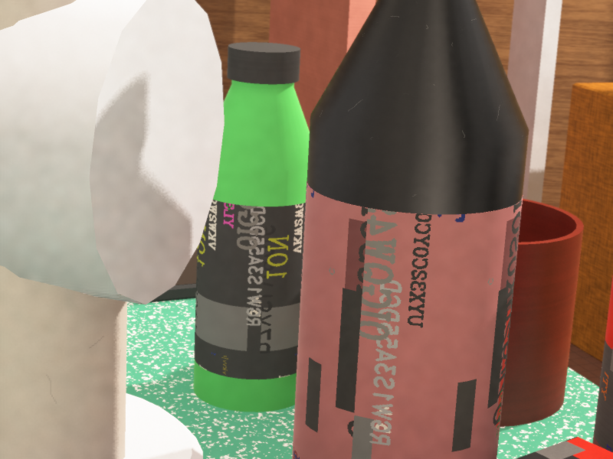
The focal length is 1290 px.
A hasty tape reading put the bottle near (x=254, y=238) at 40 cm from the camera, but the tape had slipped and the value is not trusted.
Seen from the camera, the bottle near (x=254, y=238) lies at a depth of 53 cm.
